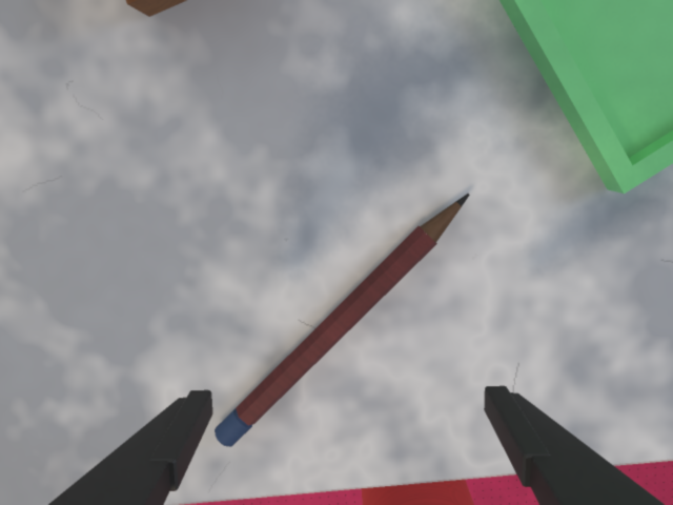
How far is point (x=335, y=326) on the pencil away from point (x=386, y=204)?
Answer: 4 cm
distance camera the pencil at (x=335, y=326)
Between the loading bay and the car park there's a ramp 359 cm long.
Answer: 19 cm
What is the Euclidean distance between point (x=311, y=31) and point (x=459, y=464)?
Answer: 15 cm
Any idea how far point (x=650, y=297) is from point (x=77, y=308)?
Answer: 19 cm
